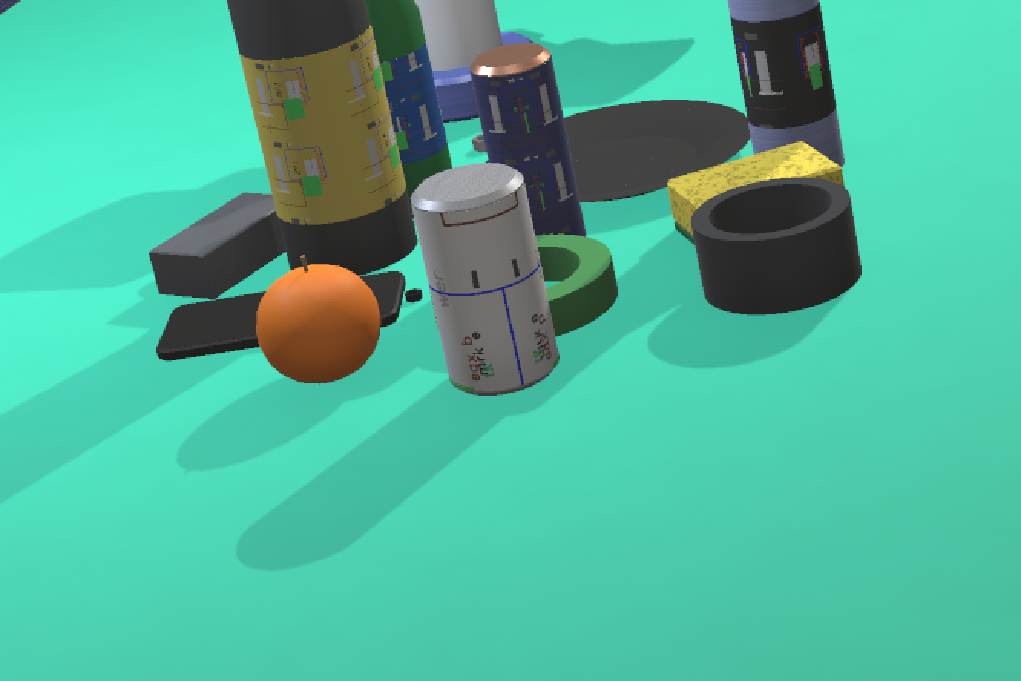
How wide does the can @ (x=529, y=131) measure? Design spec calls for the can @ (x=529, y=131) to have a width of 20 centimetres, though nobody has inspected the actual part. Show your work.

Depth ≈ 170.4 cm
Opposite edges: (486, 152), (566, 136)
Span in pixels = √((566 - 486)² + (152 - 136)²) = 82 px
Focal length ≈ 2670 px
Physical span = depth · span in pixels / focal length = 170.4 · 82 / 2670 = 5.2 cm
